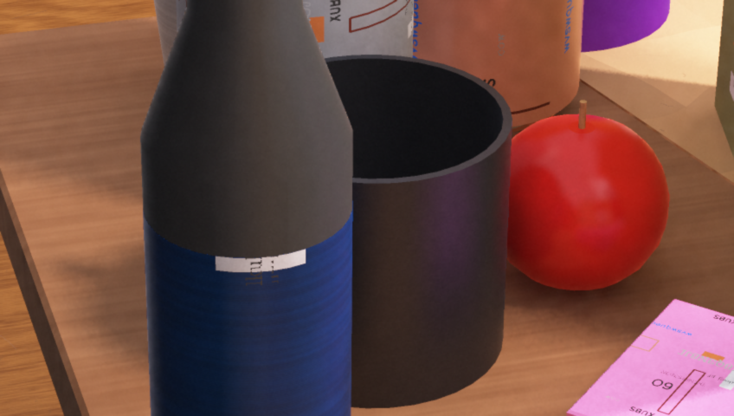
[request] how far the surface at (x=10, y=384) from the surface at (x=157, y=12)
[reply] Around 59.2 centimeters.
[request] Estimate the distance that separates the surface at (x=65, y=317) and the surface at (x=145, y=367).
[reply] approx 4.4 centimeters
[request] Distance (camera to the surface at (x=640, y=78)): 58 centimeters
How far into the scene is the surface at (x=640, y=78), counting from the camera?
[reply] Depth: 58 centimeters.
